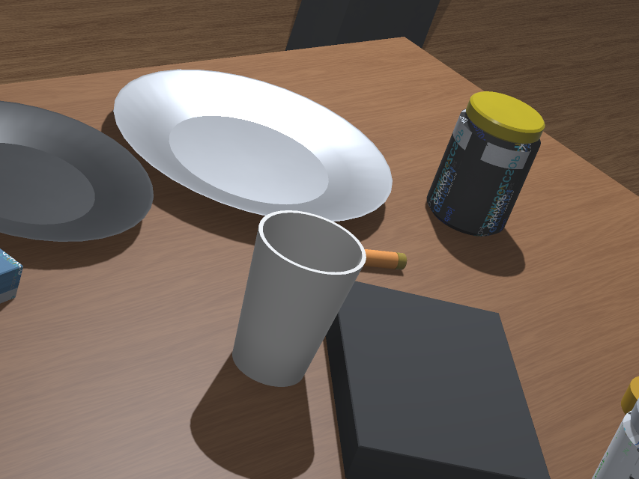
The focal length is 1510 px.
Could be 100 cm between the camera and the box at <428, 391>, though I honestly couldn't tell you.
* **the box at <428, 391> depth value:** 111 cm
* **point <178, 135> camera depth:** 139 cm
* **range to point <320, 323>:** 108 cm
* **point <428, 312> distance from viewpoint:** 121 cm
